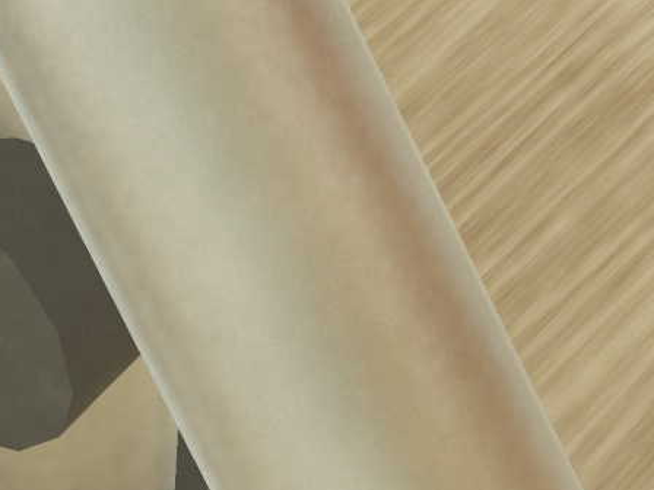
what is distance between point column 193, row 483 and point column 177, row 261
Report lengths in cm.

23.5 cm

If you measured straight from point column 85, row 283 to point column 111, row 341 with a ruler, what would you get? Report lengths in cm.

1.8 cm

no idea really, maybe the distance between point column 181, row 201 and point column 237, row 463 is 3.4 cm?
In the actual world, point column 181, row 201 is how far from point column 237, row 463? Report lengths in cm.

5.1 cm

